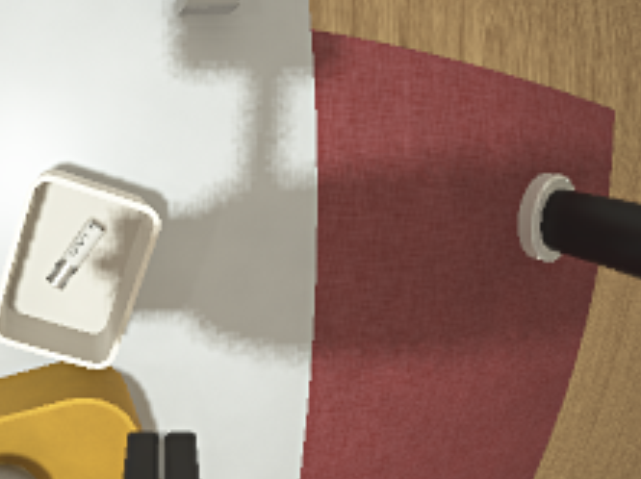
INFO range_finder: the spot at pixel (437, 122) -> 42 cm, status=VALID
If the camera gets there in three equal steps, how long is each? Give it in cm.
14 centimeters
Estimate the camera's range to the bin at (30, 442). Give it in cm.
30.9 centimeters
